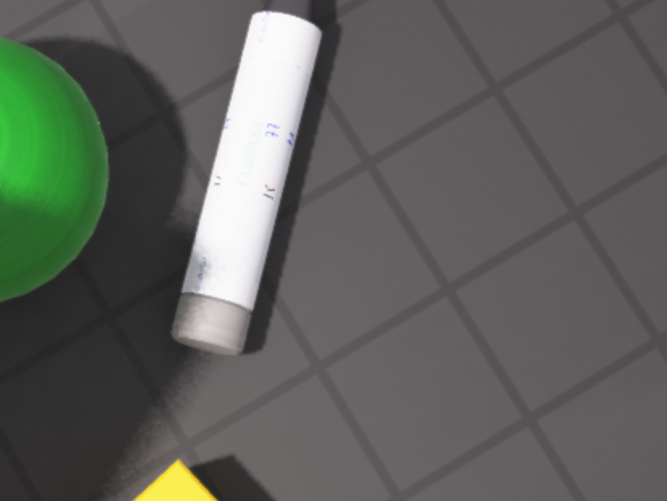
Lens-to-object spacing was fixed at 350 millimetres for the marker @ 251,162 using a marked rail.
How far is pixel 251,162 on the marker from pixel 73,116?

Straight line: 38 millimetres.

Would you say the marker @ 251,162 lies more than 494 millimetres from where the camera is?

nope

